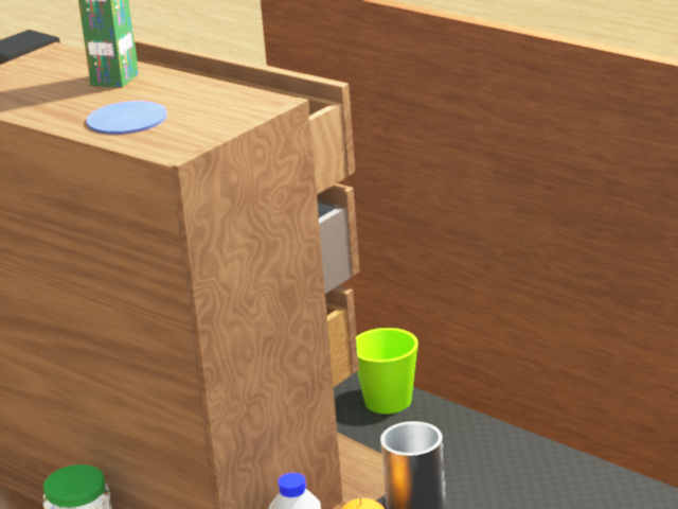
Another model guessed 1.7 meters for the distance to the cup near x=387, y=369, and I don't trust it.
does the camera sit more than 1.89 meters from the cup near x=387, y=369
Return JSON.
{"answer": true}
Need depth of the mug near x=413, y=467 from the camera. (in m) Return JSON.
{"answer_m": 2.01}
